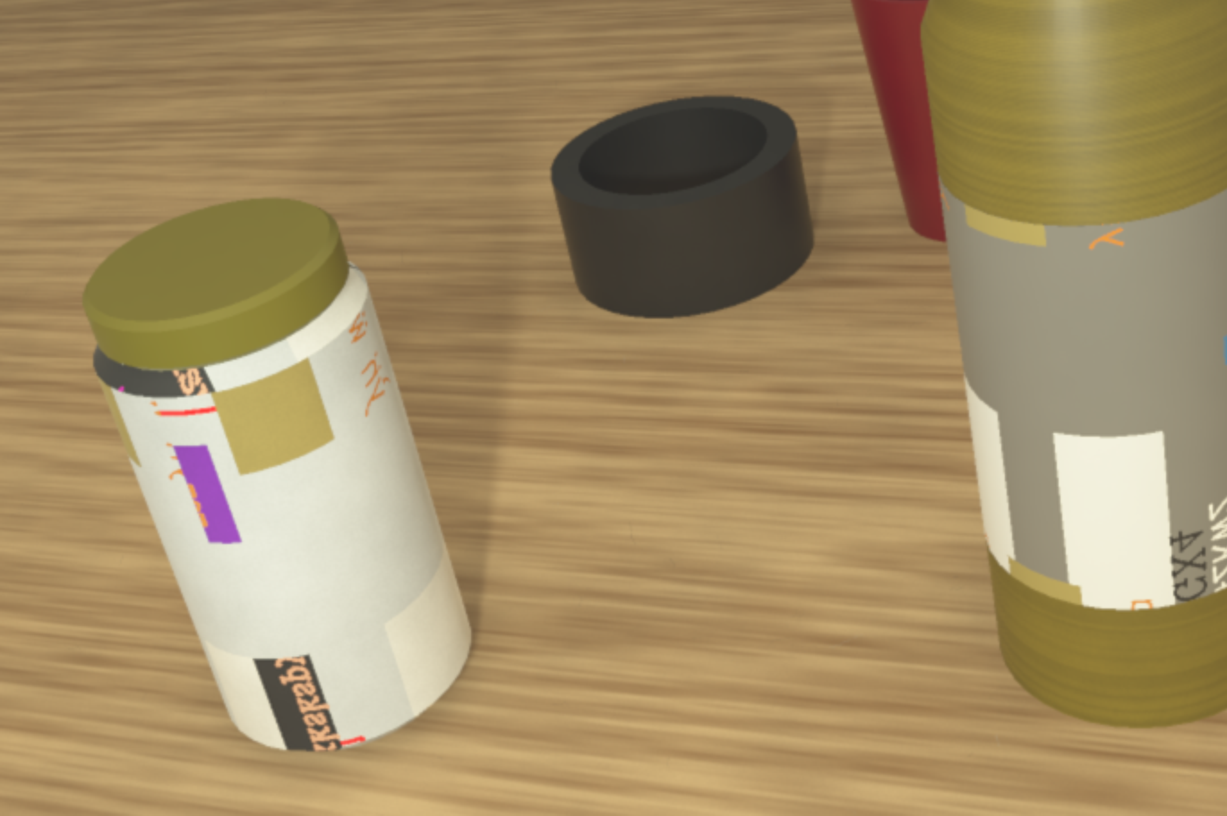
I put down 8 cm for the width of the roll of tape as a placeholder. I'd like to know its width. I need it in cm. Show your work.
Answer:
Distance from the camera ~ 73.1 cm
Endpoints: (563, 231), (805, 183)
Size in pixels = sqrt((805 - 563)**2 + (231 - 183)**2) = 247 px
Focal length ~ 1880 px
Real size = distance from the camera * size in pixels / focal length = 73.1 * 247 / 1880 = 9.6 cm
